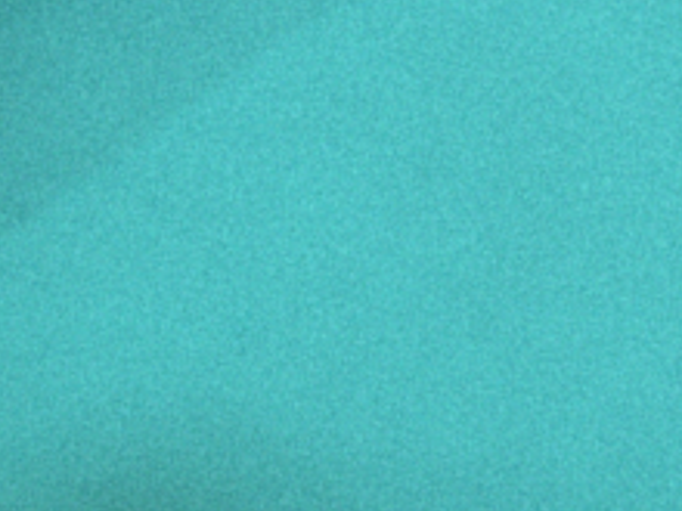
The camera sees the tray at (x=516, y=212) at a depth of 16.9 cm.
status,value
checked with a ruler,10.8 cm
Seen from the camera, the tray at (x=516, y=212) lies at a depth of 10.8 cm.
